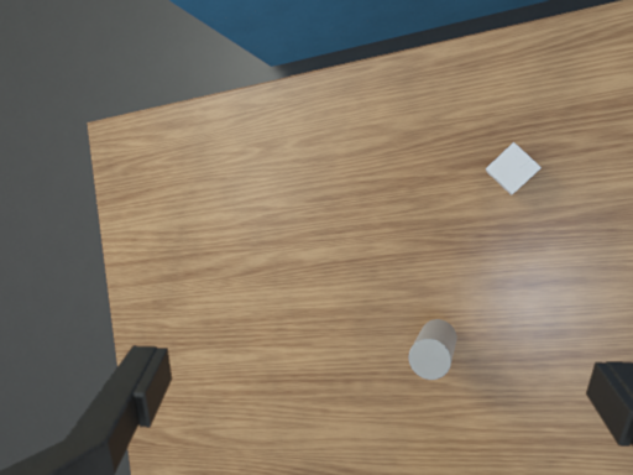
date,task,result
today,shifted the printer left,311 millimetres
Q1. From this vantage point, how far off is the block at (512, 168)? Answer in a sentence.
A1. The camera is 422 millimetres from the block at (512, 168).

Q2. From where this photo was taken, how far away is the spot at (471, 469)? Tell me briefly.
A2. Estimated at 476 millimetres.

